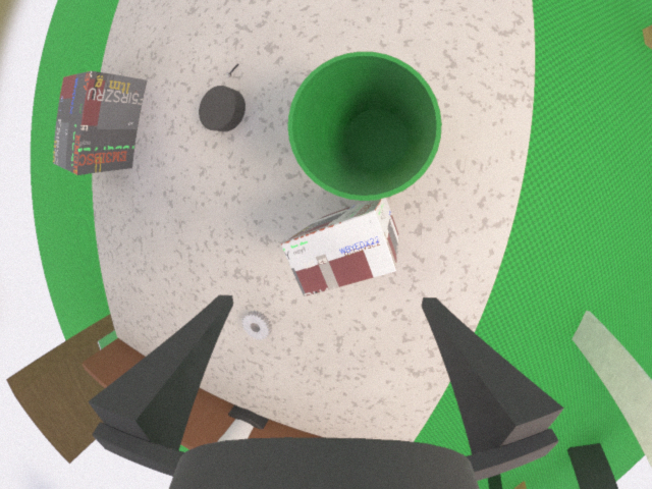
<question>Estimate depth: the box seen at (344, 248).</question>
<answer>167 mm from the camera.</answer>
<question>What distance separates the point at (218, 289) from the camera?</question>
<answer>It's 334 mm away.</answer>
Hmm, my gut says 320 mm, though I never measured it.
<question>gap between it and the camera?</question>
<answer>The depth is 334 mm.</answer>
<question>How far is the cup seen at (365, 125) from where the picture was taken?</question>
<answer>The depth is 231 mm.</answer>
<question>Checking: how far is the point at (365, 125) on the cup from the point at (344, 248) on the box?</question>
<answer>It comes to 129 mm.</answer>
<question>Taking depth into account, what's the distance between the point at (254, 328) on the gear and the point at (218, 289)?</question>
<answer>The distance is about 68 mm.</answer>
